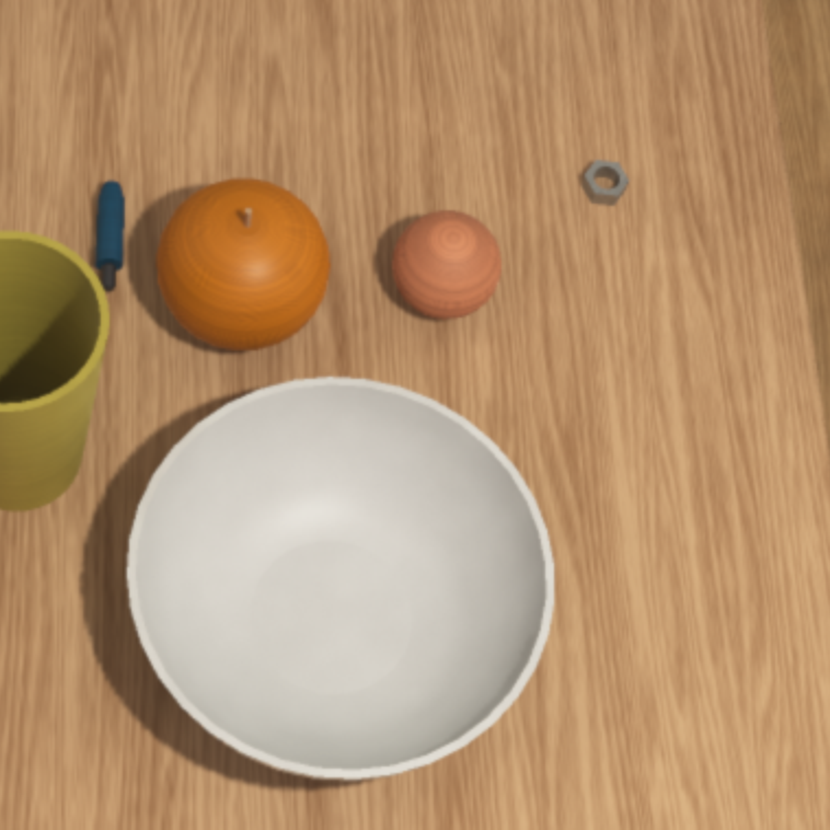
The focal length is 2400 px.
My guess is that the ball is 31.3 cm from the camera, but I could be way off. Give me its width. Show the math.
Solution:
Distance ≈ 92.7 cm
Endpoints: (393, 264), (500, 264)
Size in the image = 500 - 393 = 107 px
True size = distance × size in the image / focal length = 92.7 × 107 / 2400 = 4.1 cm
